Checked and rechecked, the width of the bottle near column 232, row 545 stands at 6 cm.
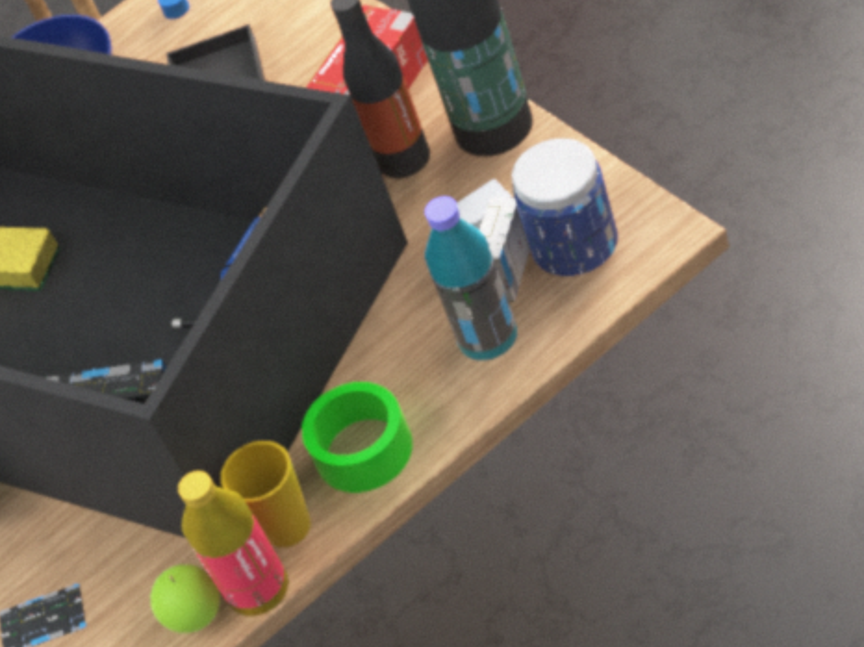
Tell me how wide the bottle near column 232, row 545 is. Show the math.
Actual size ≈ 6.0 cm, as given
So the width is 6.0 cm.
